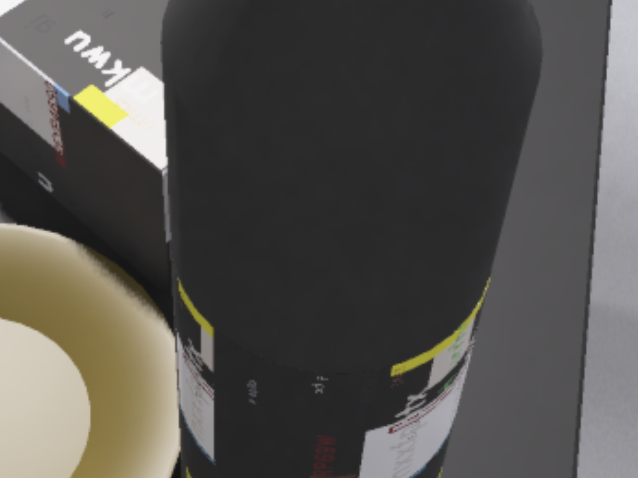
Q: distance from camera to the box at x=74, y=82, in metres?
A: 0.547
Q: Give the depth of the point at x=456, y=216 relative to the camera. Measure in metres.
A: 0.348
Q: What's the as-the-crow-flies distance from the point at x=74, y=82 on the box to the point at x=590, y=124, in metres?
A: 0.228
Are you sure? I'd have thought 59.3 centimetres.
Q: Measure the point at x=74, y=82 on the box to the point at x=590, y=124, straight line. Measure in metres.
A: 0.228
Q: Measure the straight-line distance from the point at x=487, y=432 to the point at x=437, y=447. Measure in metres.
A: 0.104
